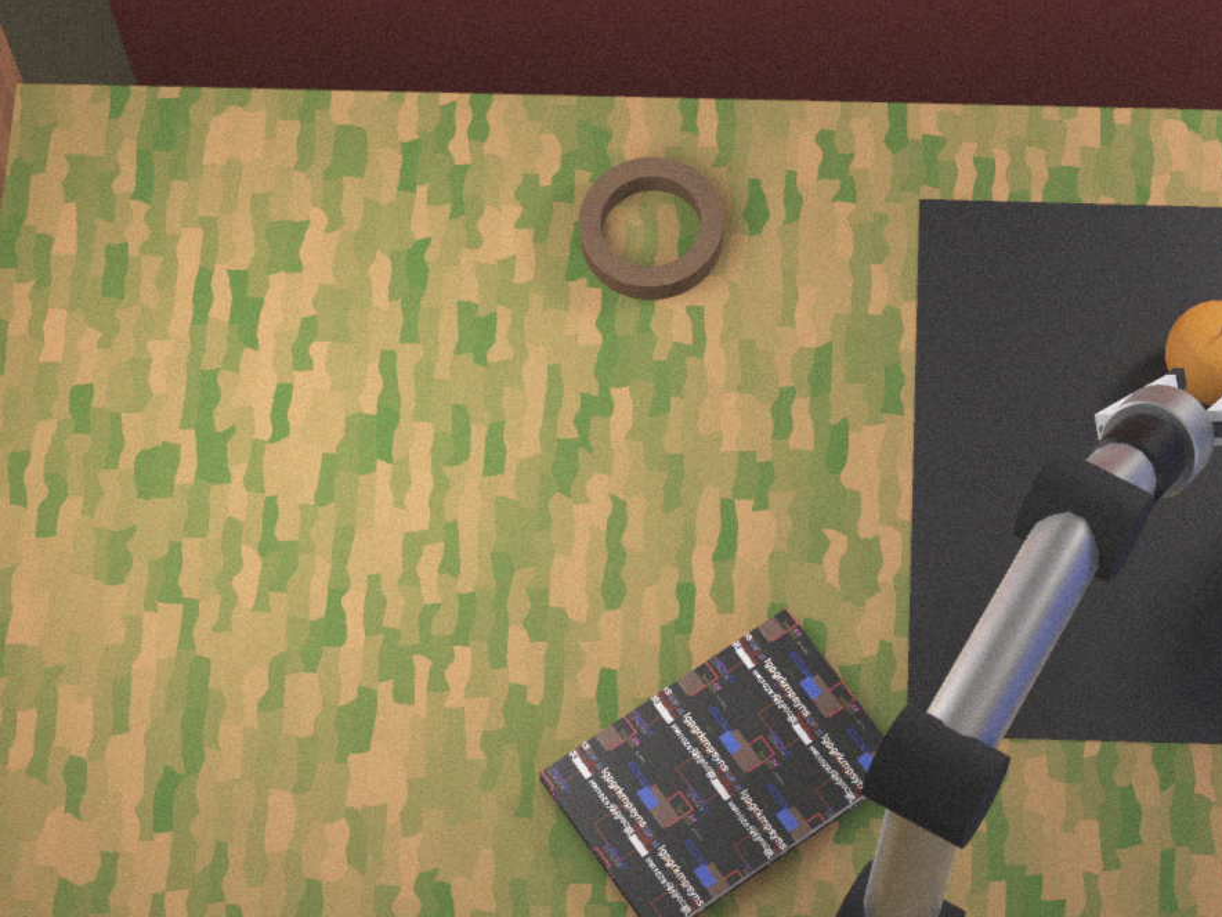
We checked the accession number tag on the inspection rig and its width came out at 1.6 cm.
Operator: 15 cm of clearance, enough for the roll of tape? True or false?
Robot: True
